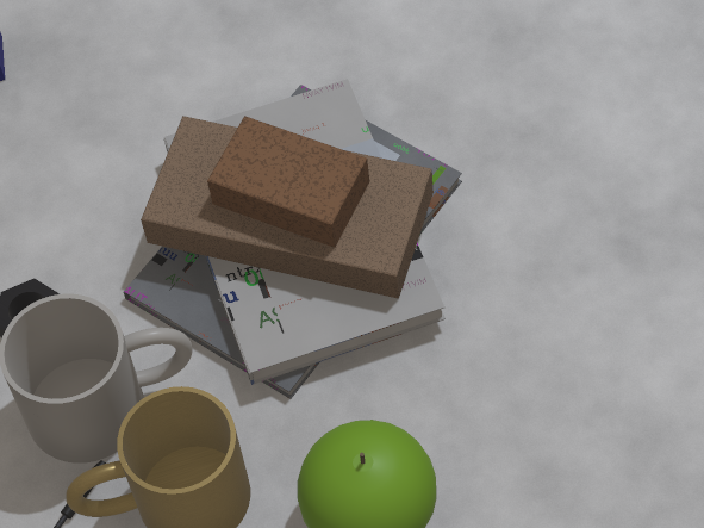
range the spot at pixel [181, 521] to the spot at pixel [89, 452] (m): 0.1
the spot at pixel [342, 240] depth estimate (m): 1.3
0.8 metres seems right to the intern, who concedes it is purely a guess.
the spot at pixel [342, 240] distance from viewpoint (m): 1.3
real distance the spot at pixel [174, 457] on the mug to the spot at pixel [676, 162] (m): 0.4
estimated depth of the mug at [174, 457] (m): 1.3
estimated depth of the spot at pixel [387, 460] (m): 1.2
